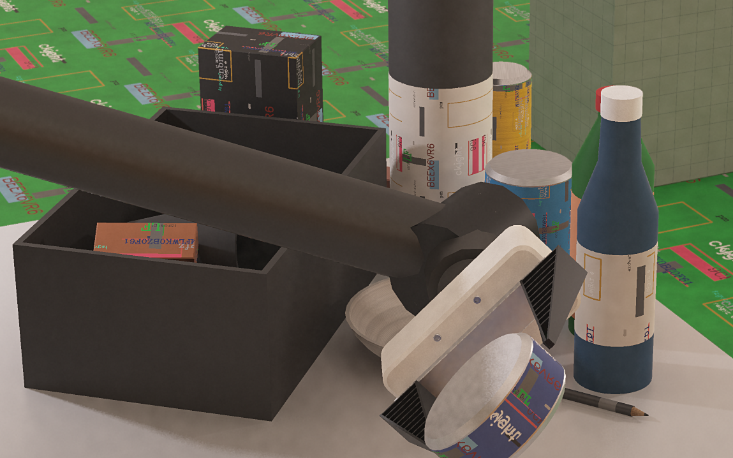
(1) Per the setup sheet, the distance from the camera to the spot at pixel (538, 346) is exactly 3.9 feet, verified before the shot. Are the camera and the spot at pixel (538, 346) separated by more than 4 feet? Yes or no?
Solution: No
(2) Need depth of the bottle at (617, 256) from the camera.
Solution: 5.1 feet
